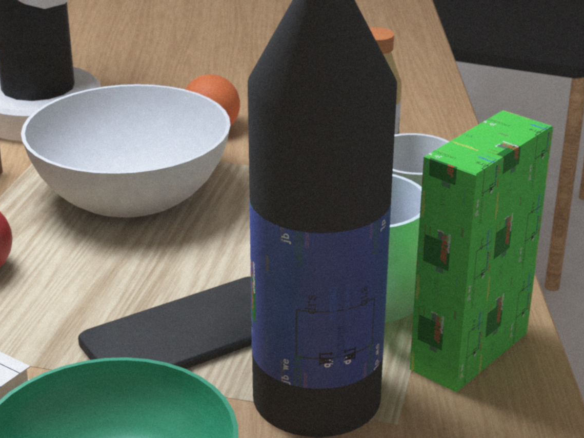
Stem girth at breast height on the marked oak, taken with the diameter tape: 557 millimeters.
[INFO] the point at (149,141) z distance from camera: 1094 millimeters
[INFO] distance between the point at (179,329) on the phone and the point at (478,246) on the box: 235 millimeters
